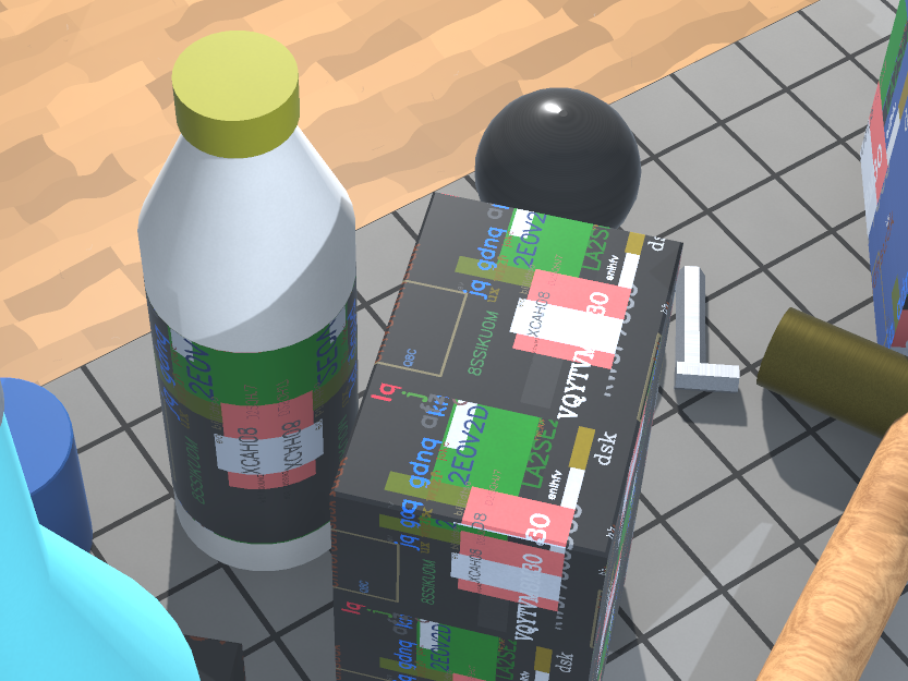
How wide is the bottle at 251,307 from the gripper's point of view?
~2.1 inches
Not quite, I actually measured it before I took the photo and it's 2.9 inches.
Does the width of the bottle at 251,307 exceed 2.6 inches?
yes
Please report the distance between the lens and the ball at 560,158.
~35.7 inches
